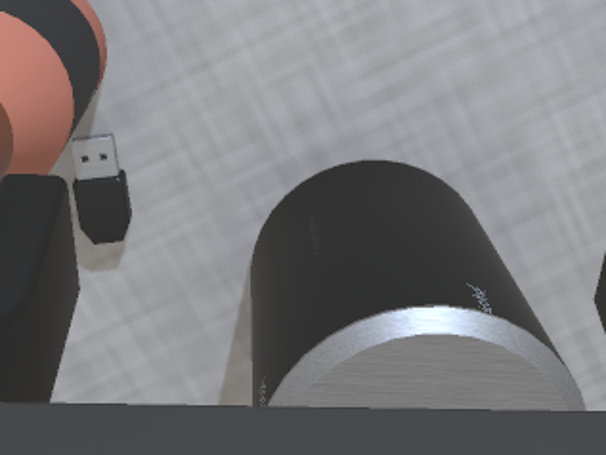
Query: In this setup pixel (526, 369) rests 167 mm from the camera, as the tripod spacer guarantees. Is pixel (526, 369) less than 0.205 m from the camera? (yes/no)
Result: Yes.
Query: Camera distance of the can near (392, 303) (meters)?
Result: 0.168 m.
